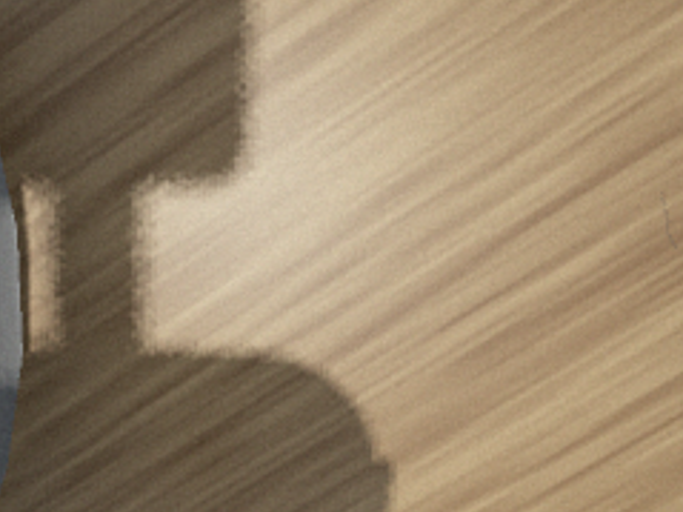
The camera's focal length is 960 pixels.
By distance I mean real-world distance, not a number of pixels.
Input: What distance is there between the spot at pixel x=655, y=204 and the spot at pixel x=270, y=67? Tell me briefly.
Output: 7.1 cm
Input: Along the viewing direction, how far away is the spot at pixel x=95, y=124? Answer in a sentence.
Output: The camera is 16.5 cm from the spot at pixel x=95, y=124.
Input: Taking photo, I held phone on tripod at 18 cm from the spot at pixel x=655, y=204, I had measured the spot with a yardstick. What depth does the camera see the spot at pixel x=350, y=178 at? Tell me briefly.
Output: 17 cm.
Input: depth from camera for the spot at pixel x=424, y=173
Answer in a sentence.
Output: The camera is 17.3 cm from the spot at pixel x=424, y=173.
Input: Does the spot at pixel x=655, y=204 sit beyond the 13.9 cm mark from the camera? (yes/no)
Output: Yes.
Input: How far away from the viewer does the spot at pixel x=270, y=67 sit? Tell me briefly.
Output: 16.6 cm.
